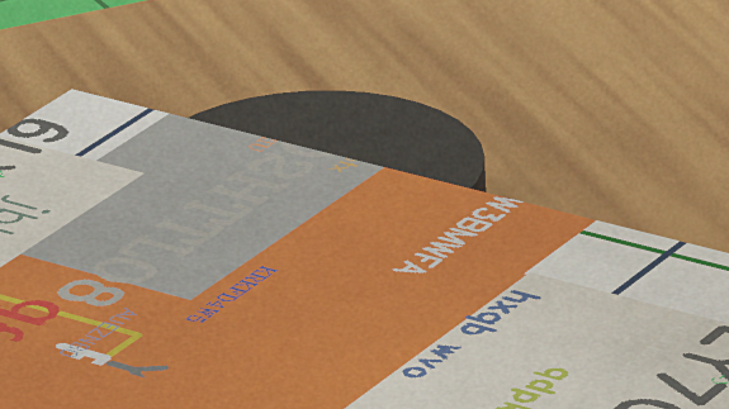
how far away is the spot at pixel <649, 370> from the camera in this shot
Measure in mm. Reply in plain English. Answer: The depth is 719 millimeters.
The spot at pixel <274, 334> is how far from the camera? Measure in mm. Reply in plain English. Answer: That's 732 millimeters.
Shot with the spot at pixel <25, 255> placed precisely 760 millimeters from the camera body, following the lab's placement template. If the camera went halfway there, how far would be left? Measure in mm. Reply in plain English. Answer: It works out to 380 millimeters.
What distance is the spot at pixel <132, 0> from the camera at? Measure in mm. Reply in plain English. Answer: 921 millimeters from the camera.
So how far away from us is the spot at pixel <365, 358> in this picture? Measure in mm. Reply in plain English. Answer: 729 millimeters.
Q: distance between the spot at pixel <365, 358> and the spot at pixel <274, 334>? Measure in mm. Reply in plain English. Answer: 14 millimeters
